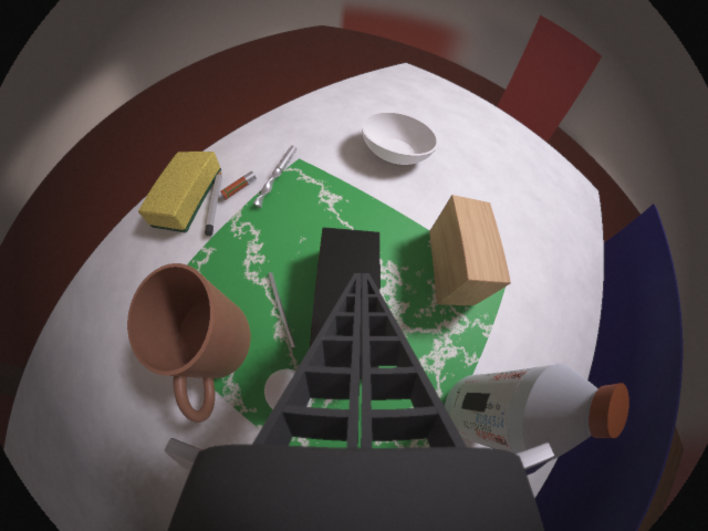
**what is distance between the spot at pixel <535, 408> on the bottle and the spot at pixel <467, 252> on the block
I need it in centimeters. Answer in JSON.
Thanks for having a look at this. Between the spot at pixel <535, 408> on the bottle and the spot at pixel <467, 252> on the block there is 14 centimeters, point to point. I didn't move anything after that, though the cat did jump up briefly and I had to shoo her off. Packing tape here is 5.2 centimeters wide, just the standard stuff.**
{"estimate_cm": 14}

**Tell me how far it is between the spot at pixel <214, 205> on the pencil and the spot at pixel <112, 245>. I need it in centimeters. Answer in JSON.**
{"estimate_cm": 19.5}

